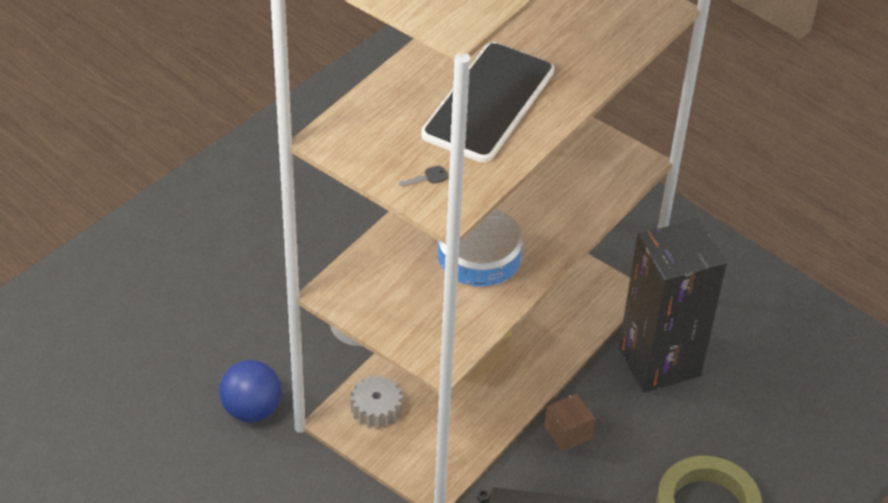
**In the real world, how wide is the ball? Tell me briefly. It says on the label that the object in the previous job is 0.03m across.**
About 0.07m across.

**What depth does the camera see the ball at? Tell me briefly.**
Roughly 1.84m.

